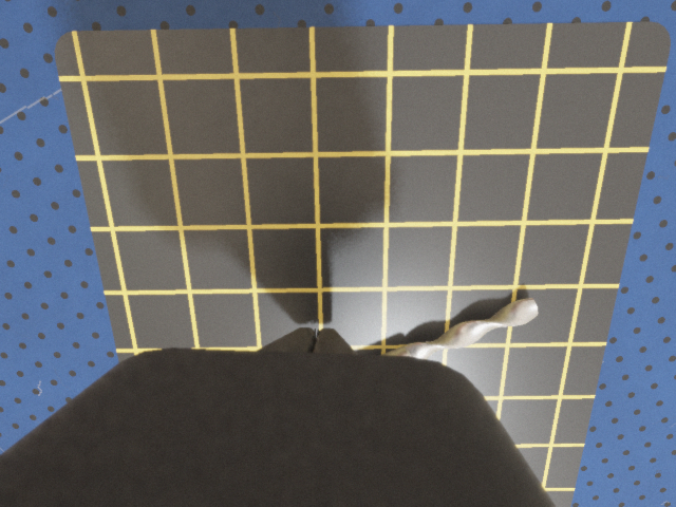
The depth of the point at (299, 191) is 132 mm.
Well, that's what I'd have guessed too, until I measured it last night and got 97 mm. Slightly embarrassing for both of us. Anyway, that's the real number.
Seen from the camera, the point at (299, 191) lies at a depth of 97 mm.
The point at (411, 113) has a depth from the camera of 92 mm.
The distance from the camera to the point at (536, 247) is 101 mm.
